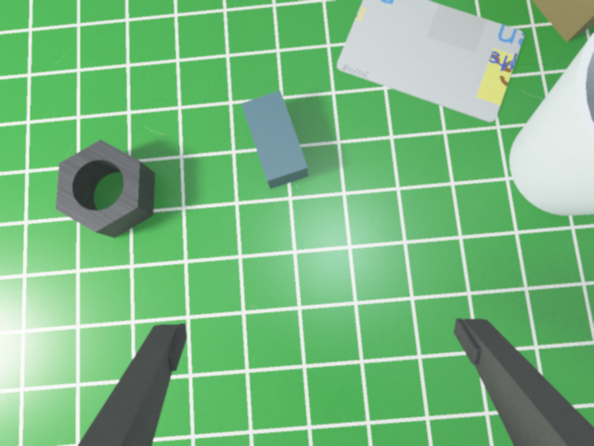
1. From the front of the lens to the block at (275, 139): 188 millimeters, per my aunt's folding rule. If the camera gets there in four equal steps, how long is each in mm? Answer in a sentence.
It works out to 47 millimeters.
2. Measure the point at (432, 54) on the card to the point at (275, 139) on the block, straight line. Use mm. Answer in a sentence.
I get 88 millimeters.
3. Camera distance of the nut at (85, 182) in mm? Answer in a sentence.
The camera is 193 millimeters from the nut at (85, 182).
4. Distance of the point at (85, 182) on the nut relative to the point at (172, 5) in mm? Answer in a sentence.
I get 99 millimeters.
